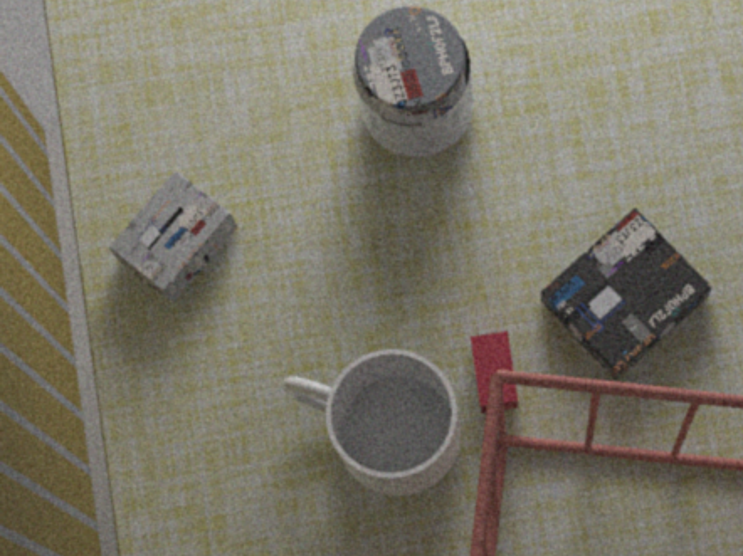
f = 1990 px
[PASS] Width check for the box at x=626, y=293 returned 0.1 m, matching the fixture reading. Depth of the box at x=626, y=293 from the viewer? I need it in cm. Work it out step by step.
Actual span = 10.0 cm (given)
Edge pixels: (576, 337), (674, 248)
Span in the image = sqrt((674 - 576)^2 + (337 - 248)^2) = 132 px
Distance = focal length * actual span / span in the image = 1990 * 10.0 / 132 = 150.8 cm
